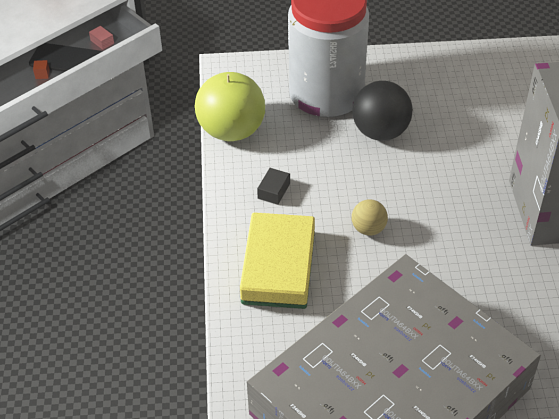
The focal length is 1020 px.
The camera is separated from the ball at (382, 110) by 1097 millimeters.
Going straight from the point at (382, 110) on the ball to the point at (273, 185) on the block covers 144 millimeters.
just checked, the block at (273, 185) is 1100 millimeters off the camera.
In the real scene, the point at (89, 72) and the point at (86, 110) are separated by 218 millimeters, point to point.
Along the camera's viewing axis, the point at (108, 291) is 2204 millimeters out.
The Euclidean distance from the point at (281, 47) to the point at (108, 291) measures 896 millimeters.
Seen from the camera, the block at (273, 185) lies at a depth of 1100 millimeters.
